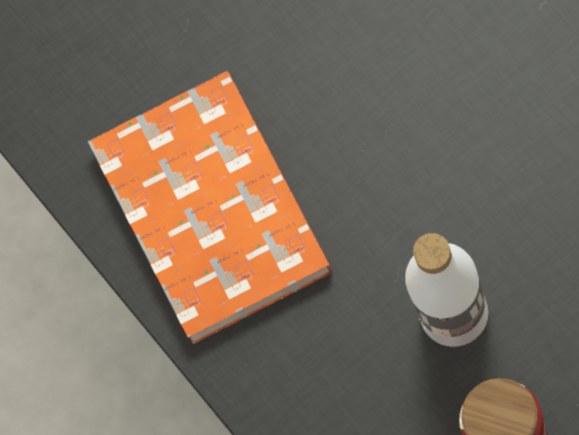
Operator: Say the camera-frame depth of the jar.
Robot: 2.68 m.
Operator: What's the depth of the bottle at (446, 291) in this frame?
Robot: 2.66 m.
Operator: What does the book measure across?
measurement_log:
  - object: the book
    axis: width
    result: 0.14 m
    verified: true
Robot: 0.14 m.
